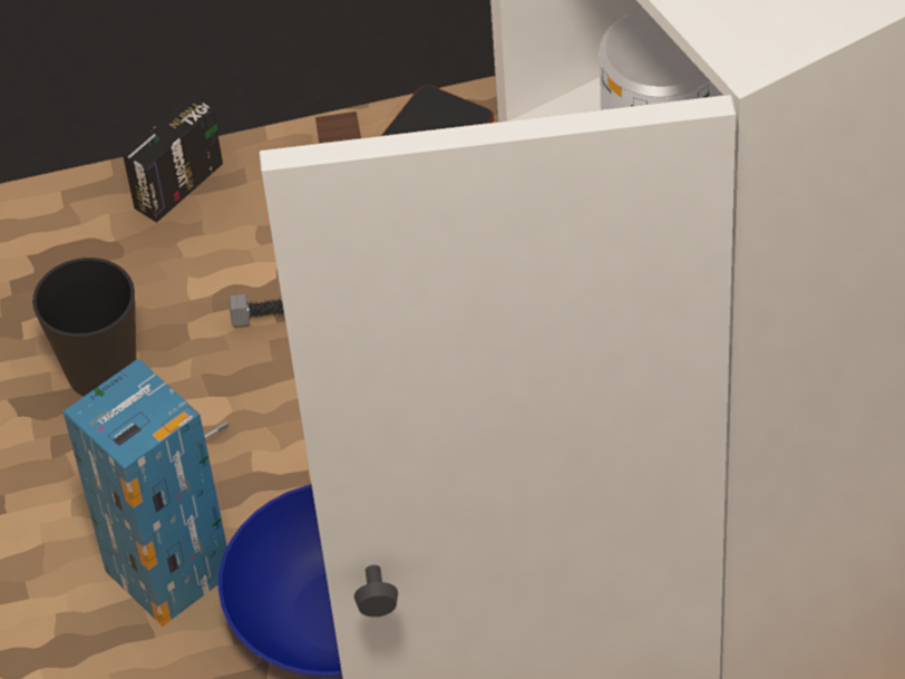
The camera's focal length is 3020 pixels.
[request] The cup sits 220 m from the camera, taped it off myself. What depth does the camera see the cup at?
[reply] 220 m can't be right. It looks like about 2.5 m.
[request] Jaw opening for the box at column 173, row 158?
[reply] 0.1 m
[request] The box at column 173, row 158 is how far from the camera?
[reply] 2.5 m
